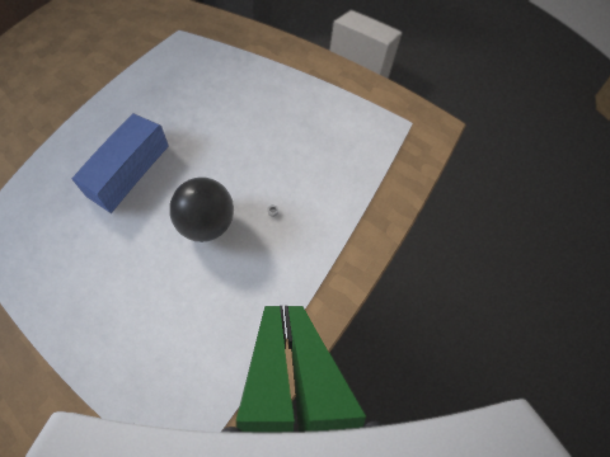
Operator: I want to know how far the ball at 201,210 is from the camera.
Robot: 0.262m
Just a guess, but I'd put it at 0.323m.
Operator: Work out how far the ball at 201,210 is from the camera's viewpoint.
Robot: 0.262m
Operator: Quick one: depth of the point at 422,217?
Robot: 1.339m
